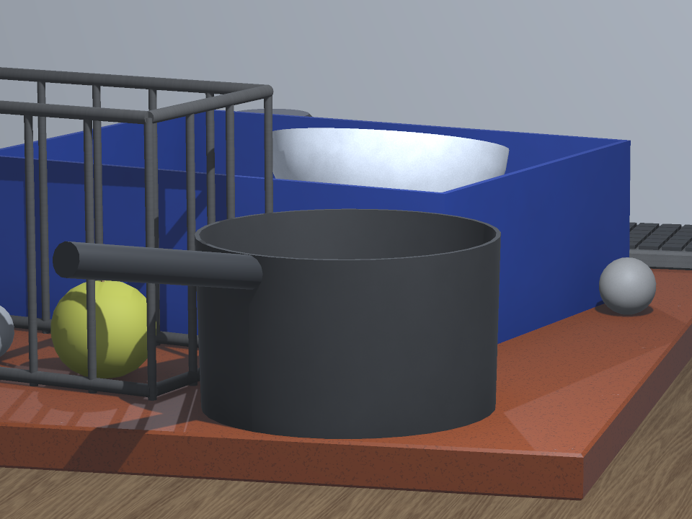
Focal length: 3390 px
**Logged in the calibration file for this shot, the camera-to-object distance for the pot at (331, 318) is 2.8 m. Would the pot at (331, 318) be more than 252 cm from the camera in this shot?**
Yes

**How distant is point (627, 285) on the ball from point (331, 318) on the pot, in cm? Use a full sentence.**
The straight-line distance between point (331, 318) on the pot and point (627, 285) on the ball is 59 cm.

